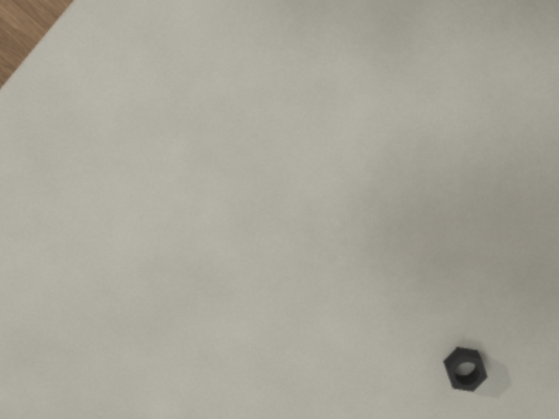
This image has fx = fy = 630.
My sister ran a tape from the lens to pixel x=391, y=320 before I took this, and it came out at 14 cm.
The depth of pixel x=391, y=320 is 14 cm.
